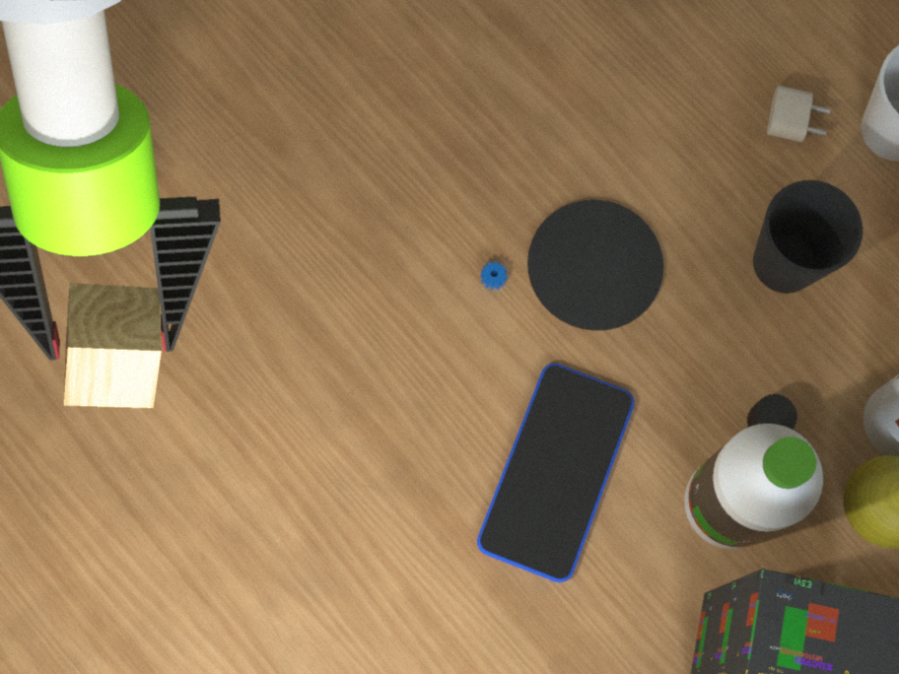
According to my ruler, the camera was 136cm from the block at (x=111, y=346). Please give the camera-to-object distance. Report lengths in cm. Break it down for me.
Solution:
Distance = 136.0 cm (given)
So the depth is 136.0 cm.
